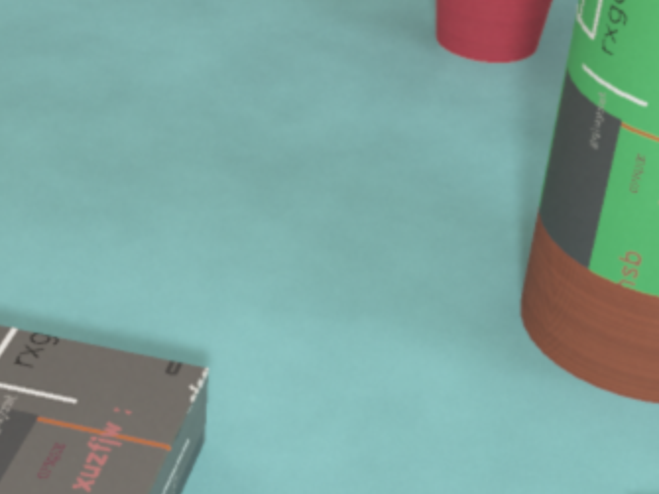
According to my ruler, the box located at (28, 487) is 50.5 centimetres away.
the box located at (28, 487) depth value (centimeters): 50.5
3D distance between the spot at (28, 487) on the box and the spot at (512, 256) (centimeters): 29.9
